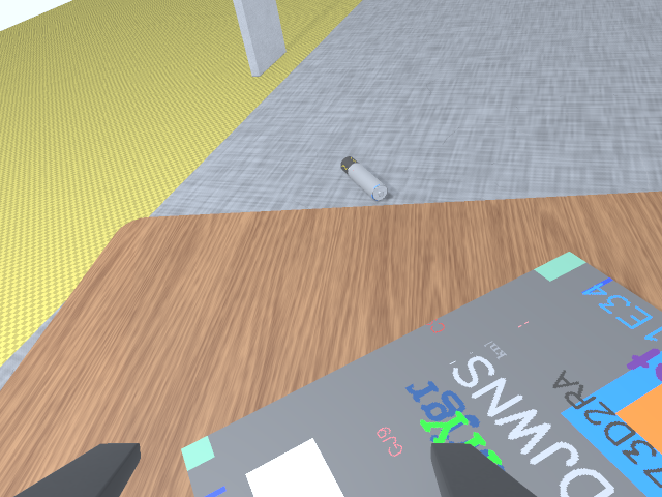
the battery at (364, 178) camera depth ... 31.2 cm
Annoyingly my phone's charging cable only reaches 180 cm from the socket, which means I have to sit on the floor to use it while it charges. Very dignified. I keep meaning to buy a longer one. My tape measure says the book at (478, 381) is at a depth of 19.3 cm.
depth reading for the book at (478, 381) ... 19.3 cm
